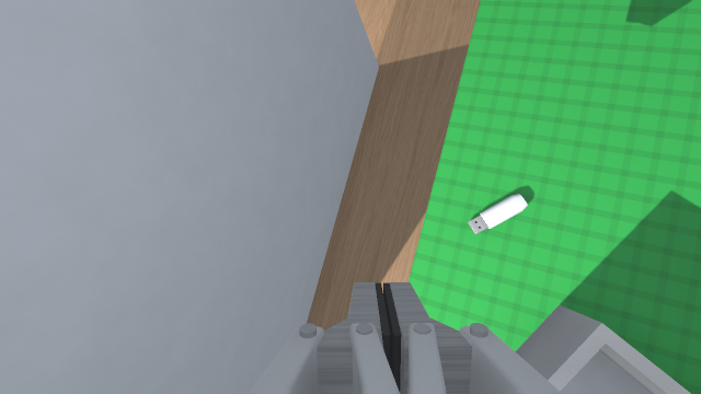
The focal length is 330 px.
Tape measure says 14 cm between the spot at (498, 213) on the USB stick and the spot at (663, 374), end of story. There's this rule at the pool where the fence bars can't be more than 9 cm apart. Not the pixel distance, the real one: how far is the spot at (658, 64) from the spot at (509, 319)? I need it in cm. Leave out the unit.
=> 24.9
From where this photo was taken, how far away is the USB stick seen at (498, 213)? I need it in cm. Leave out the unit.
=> 28.7
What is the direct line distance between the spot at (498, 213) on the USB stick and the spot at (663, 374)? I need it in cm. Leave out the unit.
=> 14
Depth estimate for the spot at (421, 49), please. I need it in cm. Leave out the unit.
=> 117
